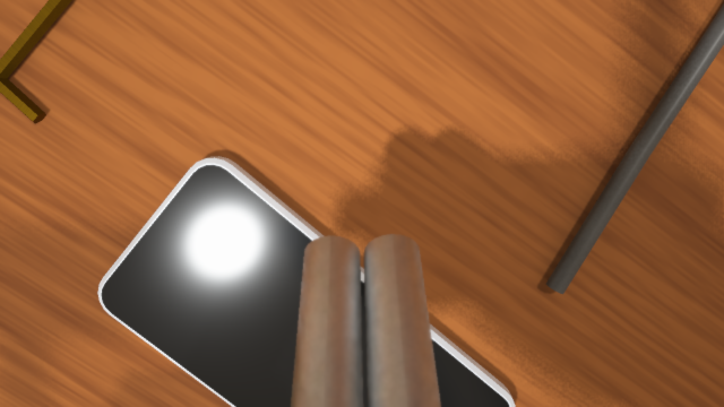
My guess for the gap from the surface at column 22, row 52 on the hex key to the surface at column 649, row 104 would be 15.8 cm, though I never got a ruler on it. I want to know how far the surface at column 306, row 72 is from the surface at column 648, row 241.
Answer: 13.1 cm
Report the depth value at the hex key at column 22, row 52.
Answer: 16 cm
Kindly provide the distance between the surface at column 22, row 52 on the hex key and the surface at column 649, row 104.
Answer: 20.4 cm
